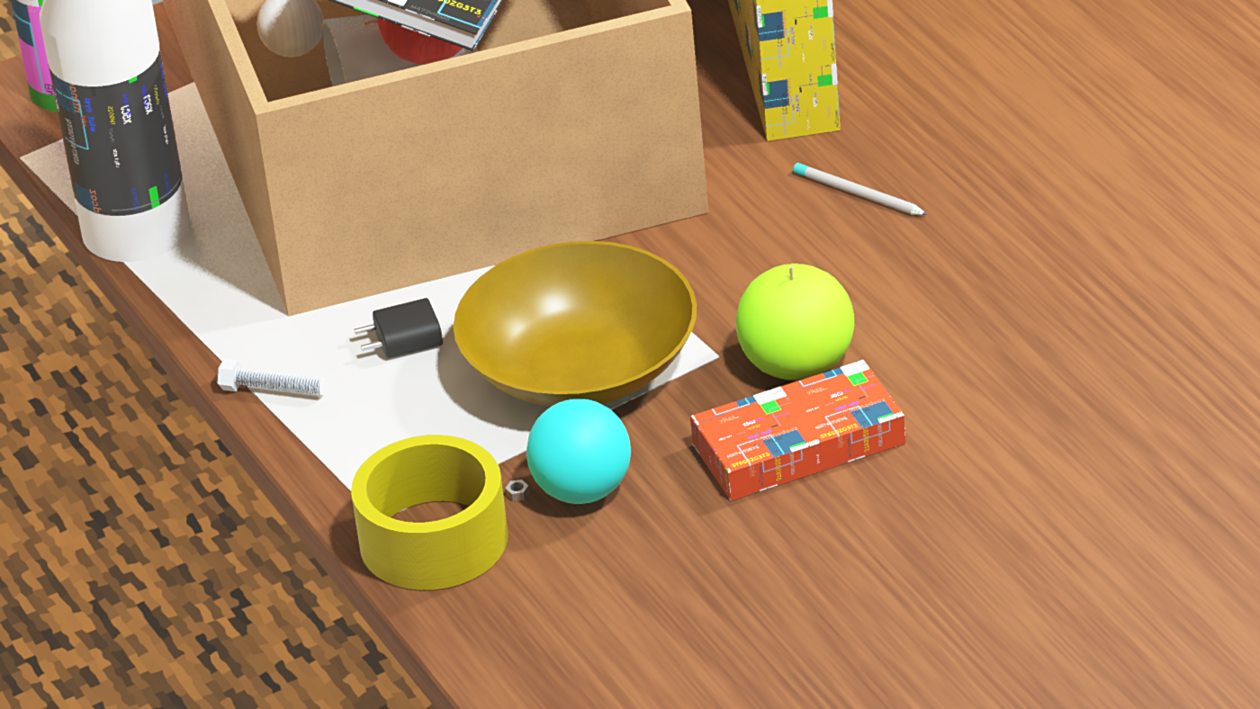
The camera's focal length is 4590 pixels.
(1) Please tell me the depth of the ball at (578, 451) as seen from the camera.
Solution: Its depth is about 9.5 feet.
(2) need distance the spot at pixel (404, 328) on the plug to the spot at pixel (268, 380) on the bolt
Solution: ~0.3 feet
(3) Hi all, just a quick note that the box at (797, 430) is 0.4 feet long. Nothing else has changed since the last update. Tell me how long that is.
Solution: 0.4 feet.
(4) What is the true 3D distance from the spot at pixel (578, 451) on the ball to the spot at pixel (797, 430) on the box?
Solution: It comes to 0.5 feet.
